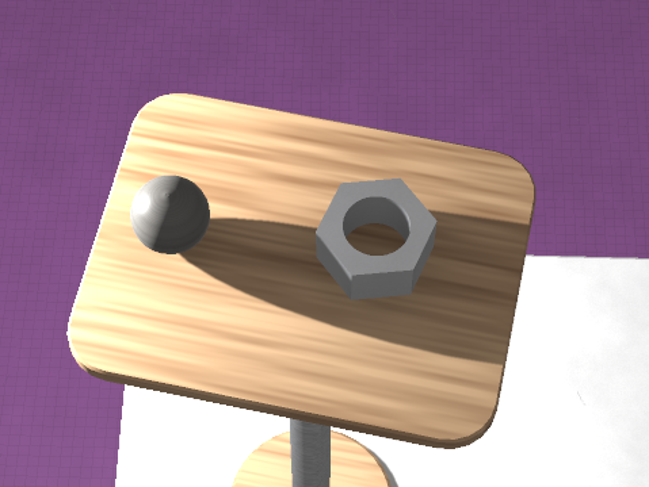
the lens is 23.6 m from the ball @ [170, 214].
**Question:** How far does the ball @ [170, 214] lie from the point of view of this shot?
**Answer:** That 23.6 m doesn't fit this picture. I'd estimate 23.6 inches.

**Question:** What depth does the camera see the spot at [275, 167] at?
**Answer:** Roughly 25.3 inches.

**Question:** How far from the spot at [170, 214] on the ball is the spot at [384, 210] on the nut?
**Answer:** Straight line: 3.2 inches.

